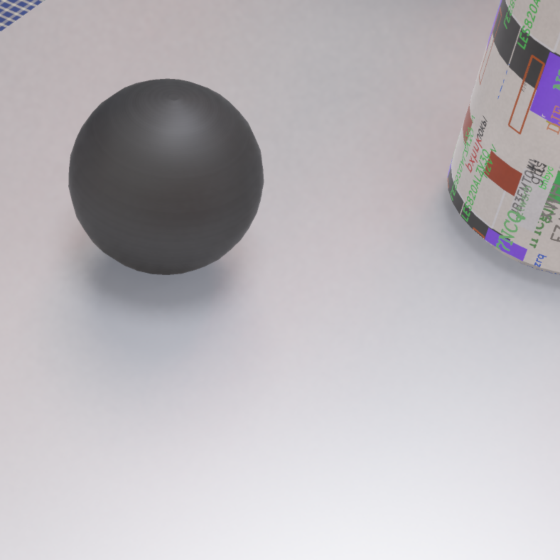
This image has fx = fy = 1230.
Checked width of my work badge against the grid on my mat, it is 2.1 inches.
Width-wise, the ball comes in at 1.8 inches.
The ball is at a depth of 11 inches.
